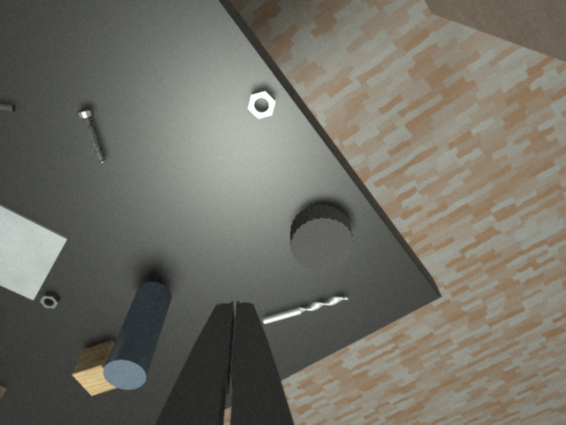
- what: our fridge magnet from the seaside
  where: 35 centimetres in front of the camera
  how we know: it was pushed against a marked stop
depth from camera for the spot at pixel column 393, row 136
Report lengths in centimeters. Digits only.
118.4
